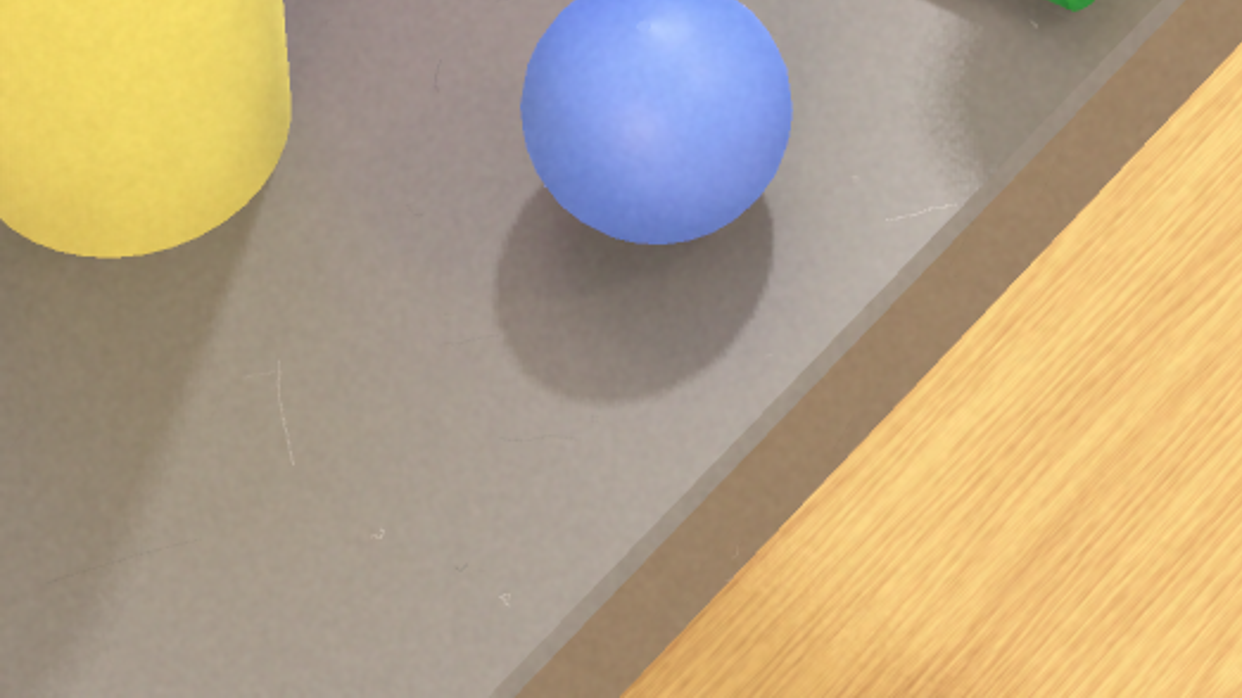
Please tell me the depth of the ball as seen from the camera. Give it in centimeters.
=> 73 centimeters
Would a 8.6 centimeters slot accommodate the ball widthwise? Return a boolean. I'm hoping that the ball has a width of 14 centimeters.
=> true
